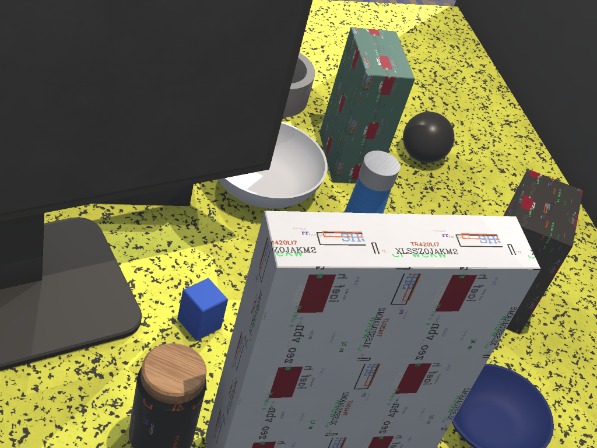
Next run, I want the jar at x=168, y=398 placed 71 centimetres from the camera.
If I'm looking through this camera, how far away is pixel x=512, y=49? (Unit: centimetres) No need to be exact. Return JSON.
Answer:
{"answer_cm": 141}
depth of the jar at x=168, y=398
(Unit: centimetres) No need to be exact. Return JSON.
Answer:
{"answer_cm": 79}
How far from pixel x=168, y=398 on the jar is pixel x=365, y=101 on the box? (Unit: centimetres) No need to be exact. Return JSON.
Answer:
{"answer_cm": 46}
